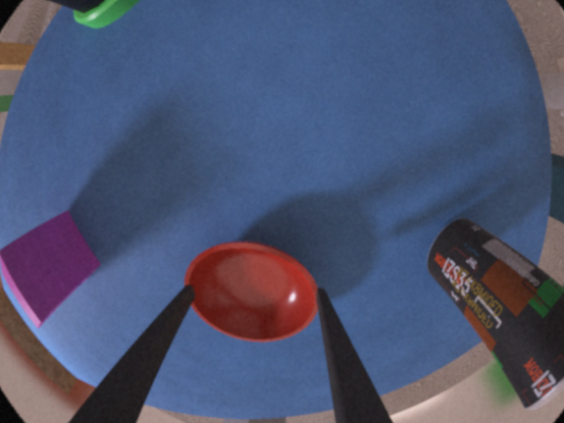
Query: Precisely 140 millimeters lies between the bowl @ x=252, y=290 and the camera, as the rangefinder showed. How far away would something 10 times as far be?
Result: 1400 millimeters
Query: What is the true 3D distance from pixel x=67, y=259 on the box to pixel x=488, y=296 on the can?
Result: 299 millimeters
